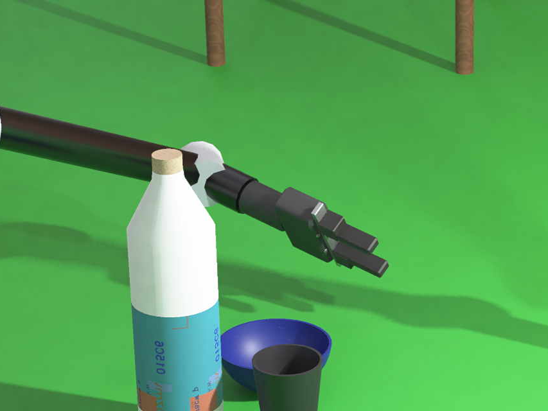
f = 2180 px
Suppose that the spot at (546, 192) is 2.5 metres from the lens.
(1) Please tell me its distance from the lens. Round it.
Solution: 2.5 metres
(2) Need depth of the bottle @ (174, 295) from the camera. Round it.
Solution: 1.9 metres
